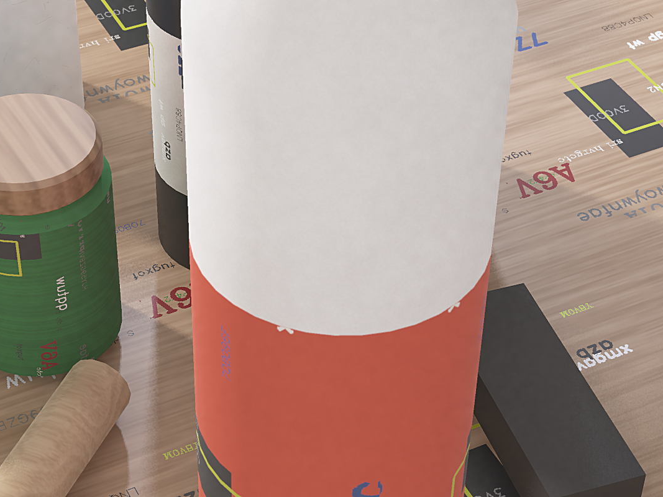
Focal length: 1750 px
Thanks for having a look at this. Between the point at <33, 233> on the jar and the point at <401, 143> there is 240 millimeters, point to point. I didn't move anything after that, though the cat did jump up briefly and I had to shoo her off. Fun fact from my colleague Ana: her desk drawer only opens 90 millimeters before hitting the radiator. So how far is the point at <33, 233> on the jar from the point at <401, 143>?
240 millimeters

